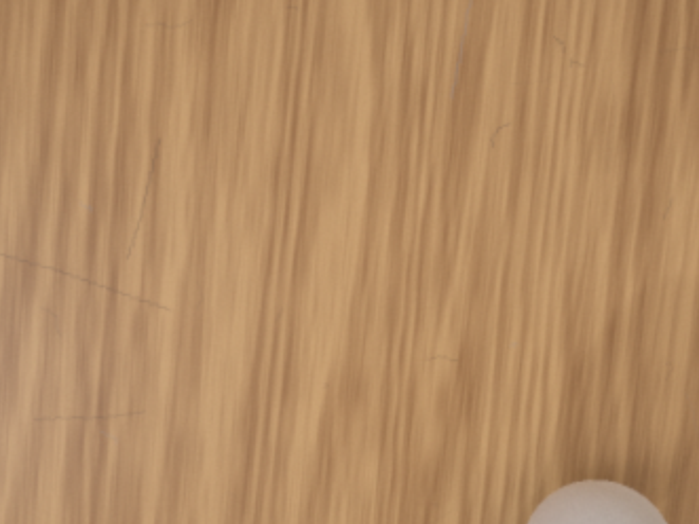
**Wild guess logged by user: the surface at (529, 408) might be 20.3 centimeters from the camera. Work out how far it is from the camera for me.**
~18.4 centimeters

